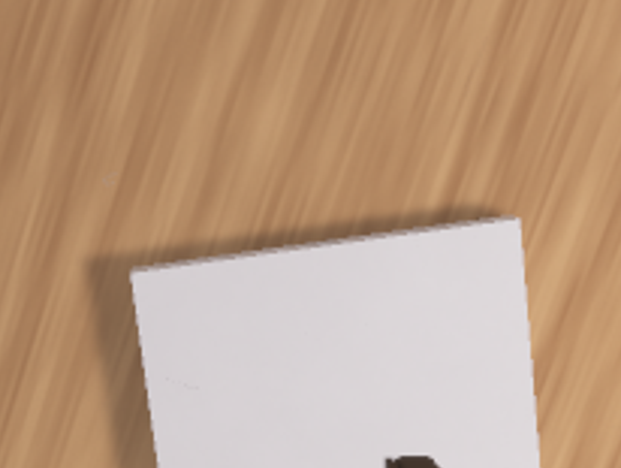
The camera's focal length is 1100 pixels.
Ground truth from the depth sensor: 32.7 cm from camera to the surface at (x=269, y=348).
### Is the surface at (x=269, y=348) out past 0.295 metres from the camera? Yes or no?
Yes.

